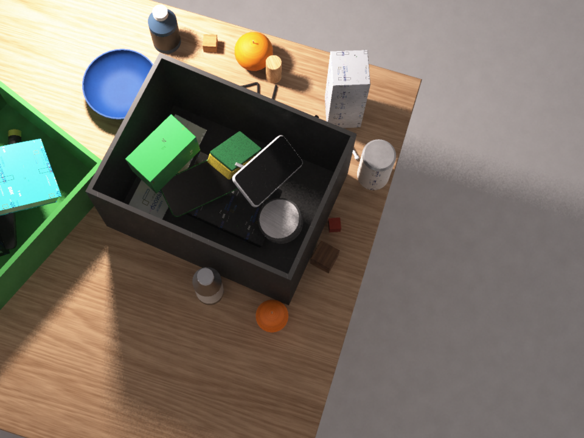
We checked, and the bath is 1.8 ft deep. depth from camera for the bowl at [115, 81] about 6.4 ft
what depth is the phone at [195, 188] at about 5.8 ft
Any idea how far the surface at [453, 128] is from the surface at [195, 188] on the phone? about 4.1 ft
